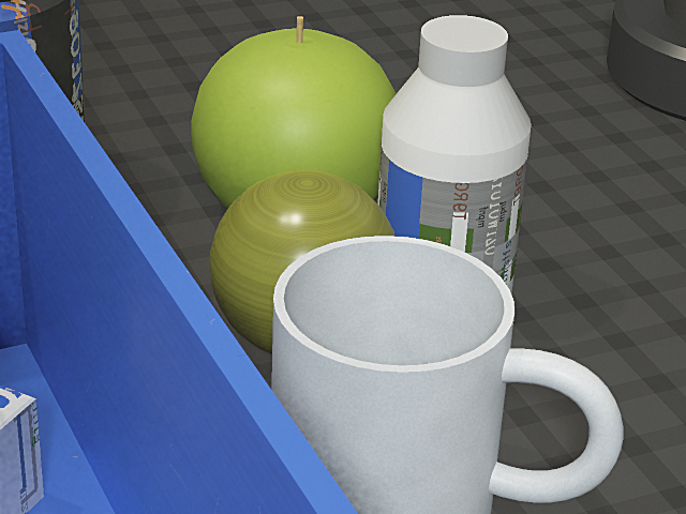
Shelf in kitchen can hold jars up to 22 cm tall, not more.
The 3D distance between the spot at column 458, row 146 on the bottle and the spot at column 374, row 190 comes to 7.9 cm.
